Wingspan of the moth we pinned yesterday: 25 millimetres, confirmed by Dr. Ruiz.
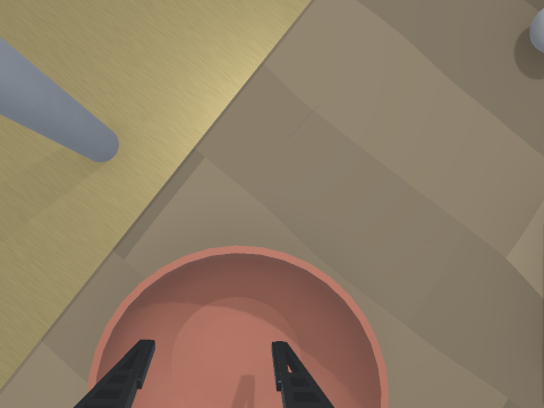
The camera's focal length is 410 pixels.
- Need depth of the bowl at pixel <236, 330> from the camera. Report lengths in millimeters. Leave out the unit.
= 206
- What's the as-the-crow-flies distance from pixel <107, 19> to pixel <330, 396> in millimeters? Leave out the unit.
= 1103
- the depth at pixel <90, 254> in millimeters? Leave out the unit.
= 993
